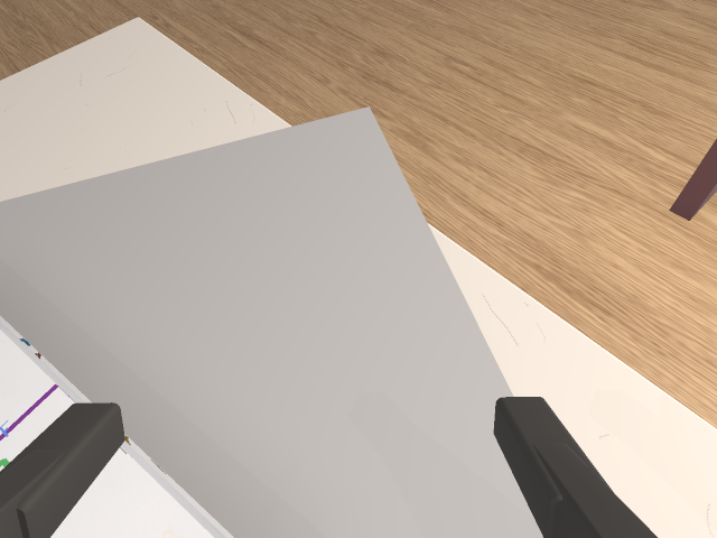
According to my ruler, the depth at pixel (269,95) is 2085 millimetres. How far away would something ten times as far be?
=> 20850 millimetres
